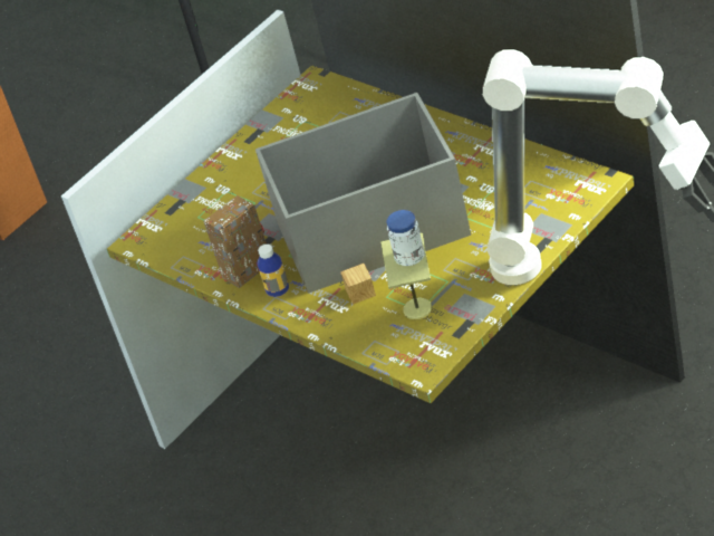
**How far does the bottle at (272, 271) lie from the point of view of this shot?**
I'd say 4.32 m.

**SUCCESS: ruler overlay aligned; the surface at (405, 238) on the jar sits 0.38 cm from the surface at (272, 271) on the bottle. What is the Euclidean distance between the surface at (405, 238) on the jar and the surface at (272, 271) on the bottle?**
It looks closer to 0.38 m, so I'd double-check that 0.38 cm.

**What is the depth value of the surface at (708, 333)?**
That's 5.03 m.

